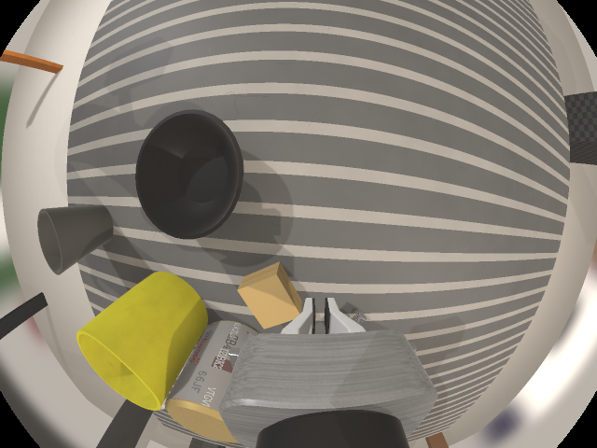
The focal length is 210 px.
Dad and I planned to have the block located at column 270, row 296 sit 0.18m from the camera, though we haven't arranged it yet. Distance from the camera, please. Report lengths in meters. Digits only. 0.162
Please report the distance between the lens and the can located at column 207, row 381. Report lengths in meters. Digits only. 0.118
